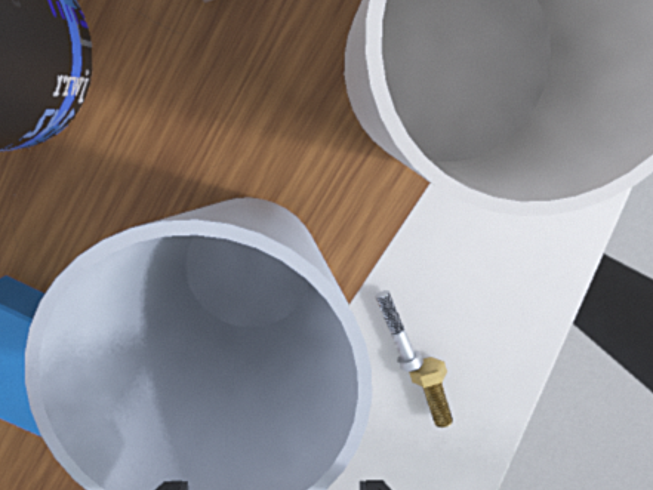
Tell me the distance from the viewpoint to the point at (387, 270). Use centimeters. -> around 21.1 cm
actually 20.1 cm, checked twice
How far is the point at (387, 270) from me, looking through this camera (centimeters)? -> 20.1 cm
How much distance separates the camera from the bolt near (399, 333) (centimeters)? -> around 20 cm
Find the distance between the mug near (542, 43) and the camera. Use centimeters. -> around 17.9 cm
